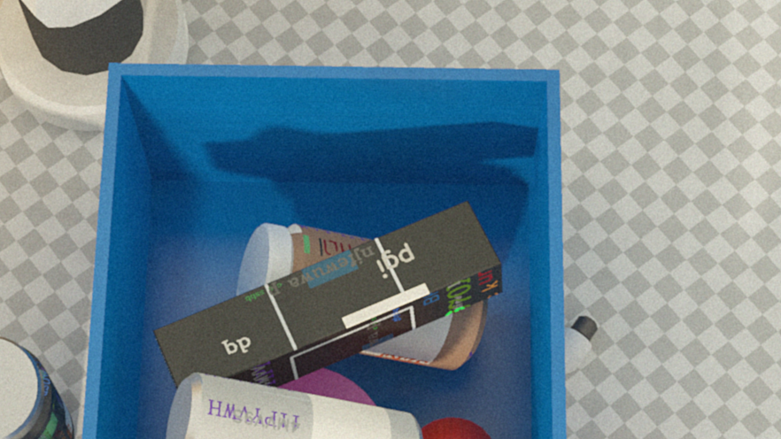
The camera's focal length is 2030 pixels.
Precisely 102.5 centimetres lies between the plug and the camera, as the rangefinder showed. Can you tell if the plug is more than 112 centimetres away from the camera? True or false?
false
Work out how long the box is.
around 15.8 centimetres
